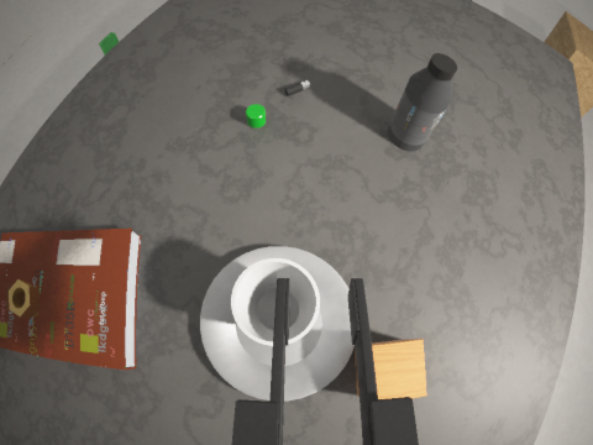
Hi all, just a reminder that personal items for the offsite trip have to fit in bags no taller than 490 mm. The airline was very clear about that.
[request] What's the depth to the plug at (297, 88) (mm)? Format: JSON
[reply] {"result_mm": 421}
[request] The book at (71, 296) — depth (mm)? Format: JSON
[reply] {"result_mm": 299}
